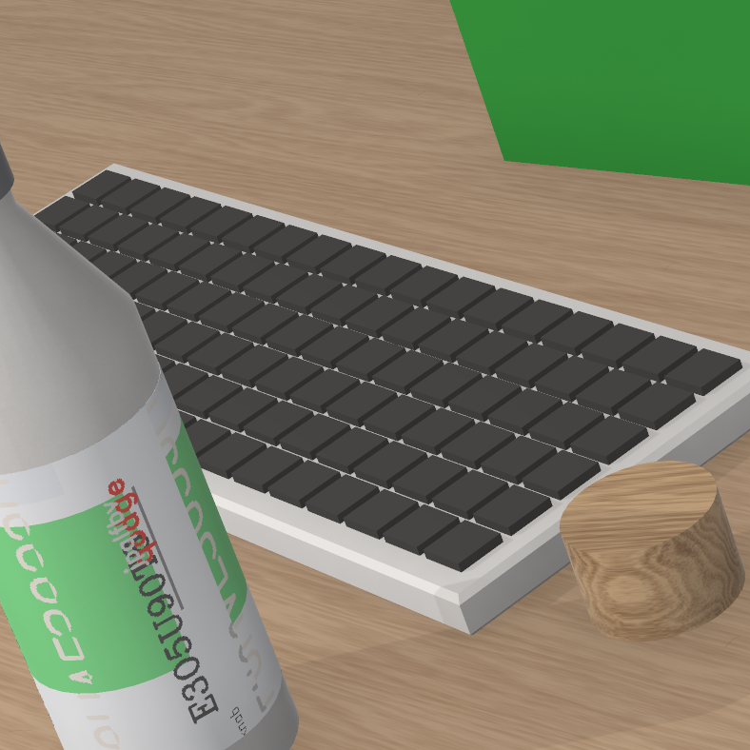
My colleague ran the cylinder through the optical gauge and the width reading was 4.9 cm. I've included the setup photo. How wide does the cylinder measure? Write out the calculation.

True size ≈ 4.9 cm, as given
So the width is 4.9 cm.
